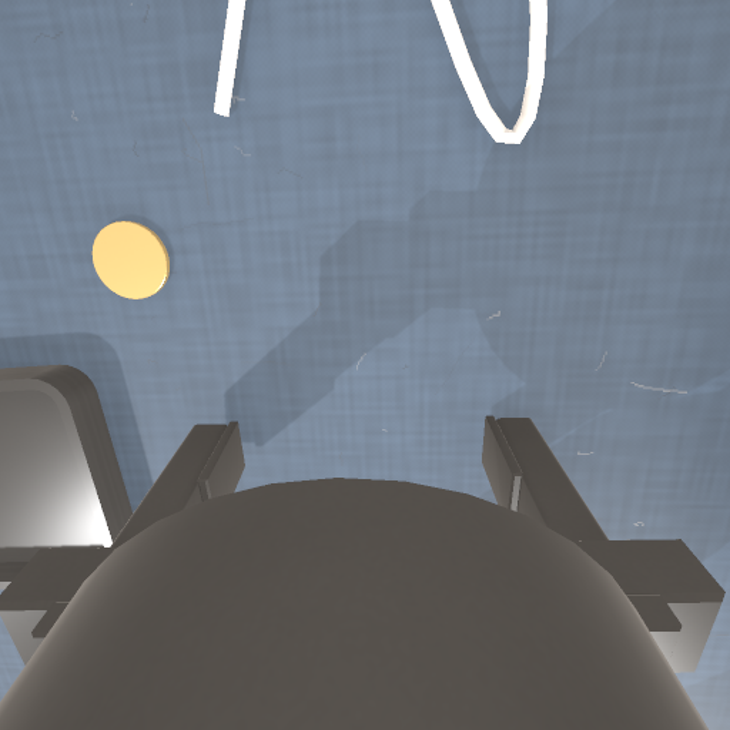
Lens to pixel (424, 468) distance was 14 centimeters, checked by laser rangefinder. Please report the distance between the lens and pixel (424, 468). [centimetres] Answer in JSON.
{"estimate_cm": 14}

